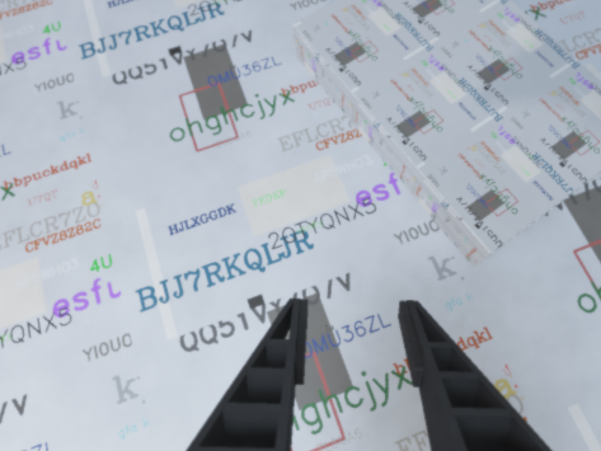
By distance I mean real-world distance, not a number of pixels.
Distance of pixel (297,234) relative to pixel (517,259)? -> 137mm
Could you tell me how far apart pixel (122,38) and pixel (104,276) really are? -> 185mm
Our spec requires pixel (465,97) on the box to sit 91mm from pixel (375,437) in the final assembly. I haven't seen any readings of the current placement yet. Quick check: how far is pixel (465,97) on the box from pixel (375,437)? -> 207mm
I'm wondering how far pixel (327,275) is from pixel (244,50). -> 182mm
